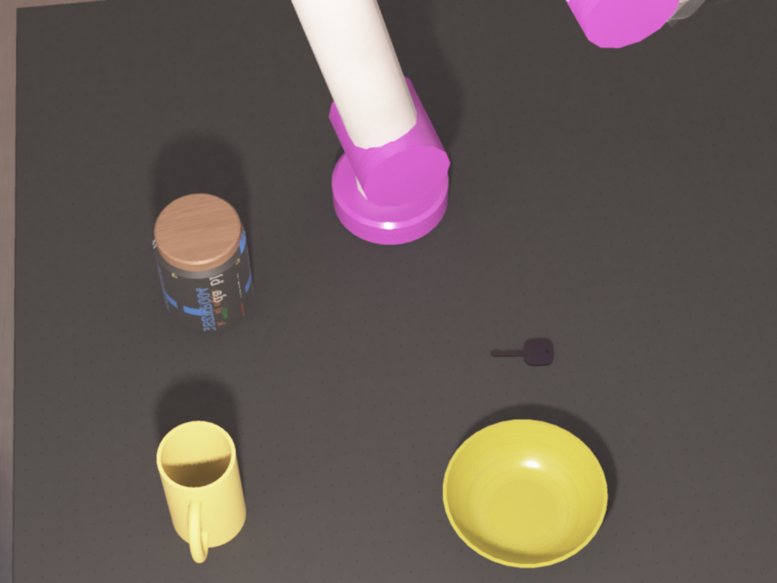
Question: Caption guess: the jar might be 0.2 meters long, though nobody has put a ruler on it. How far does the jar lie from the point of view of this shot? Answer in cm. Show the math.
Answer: Actual size ≈ 13.4 cm
Edges: (191, 195), (214, 329)
Size in pixels = sqrt((214 - 191)^2 + (329 - 195)^2) = 136 px
Focal length ≈ 1880 px
Distance = focal length * actual size / size in pixels = 1880 * 13.4 / 136 = 185.2 cm
